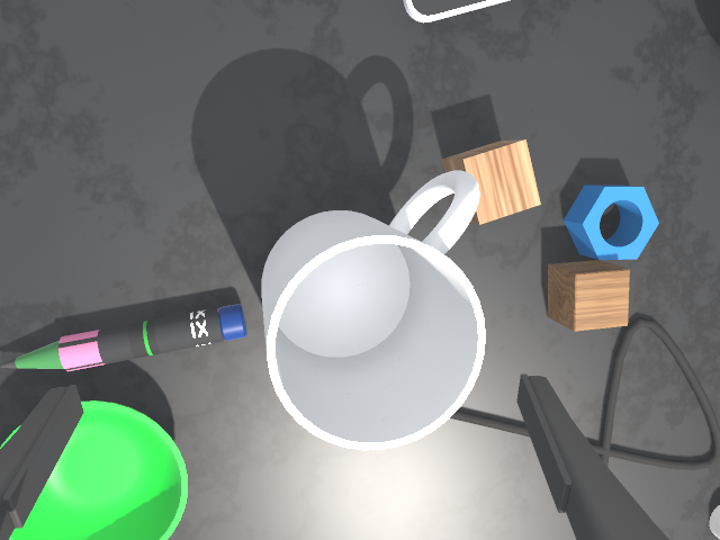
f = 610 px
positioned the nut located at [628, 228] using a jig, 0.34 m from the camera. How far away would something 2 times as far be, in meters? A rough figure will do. 0.68 m
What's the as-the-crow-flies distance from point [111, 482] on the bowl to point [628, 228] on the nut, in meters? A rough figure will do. 0.31 m
